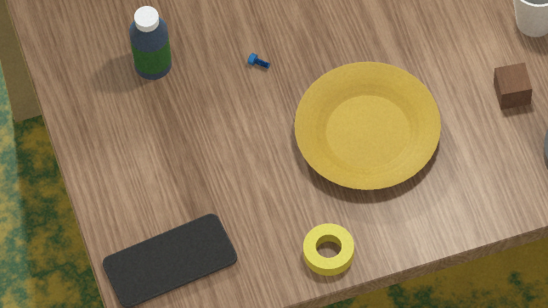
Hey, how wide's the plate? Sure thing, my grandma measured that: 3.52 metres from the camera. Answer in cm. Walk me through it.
Distance from the camera ~ 352.0 cm (from the question)
Opposite edges: (295, 126), (440, 126)
Size in pixels = 440 - 295 = 145 px
Focal length ~ 2820 px
Physical size = distance from the camera * size in pixels / focal length = 352.0 * 145 / 2820 = 18.1 cm
